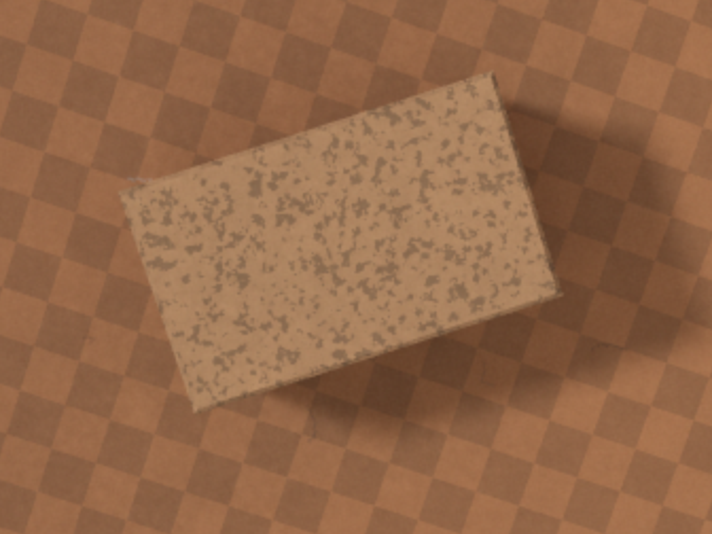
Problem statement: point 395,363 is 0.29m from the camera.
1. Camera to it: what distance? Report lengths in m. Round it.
0.29m
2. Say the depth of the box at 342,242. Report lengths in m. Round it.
approx. 0.24m
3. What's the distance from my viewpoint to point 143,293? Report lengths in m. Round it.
approx. 0.29m
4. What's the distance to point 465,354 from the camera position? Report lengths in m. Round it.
approx. 0.29m
